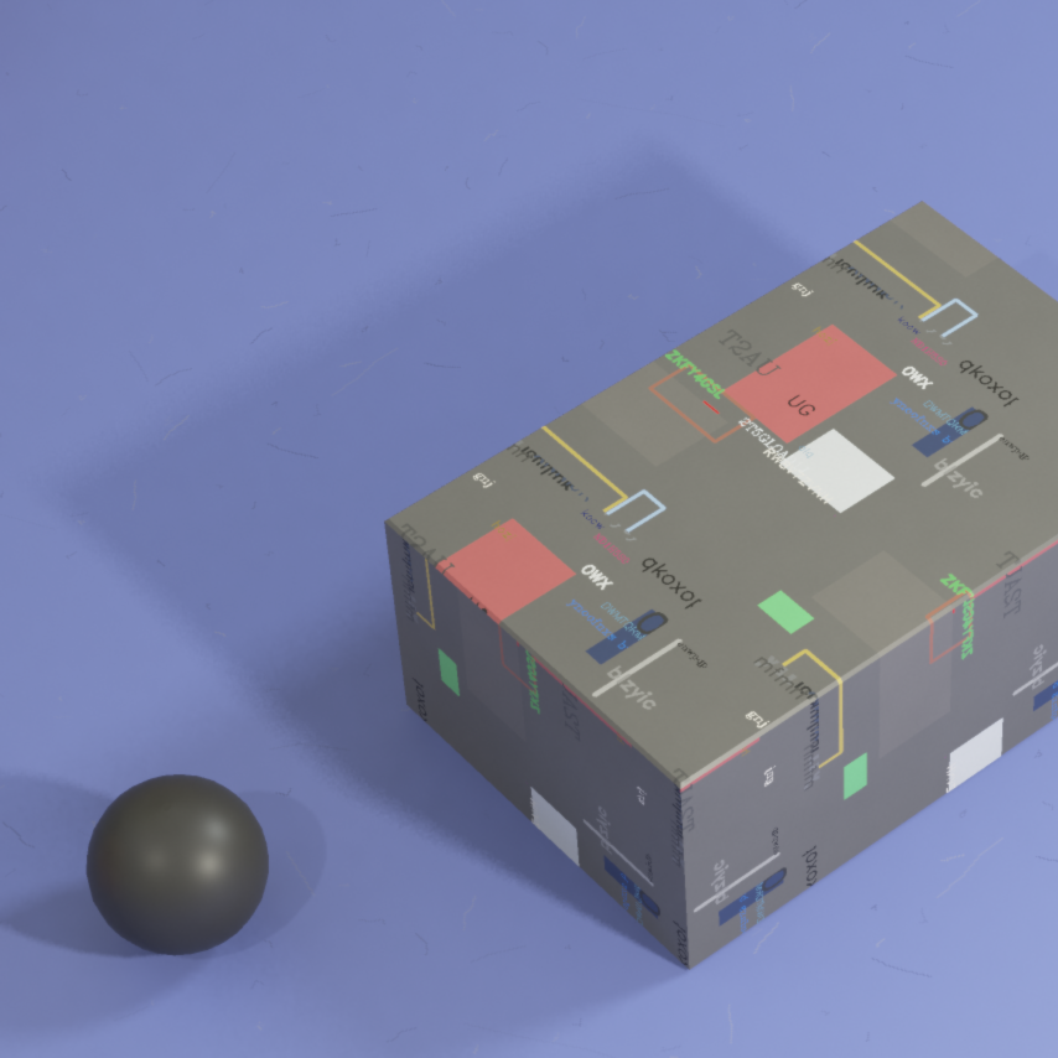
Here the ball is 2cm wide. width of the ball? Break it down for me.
True span = 2.0 cm, as given
Answer: 2.0 cm
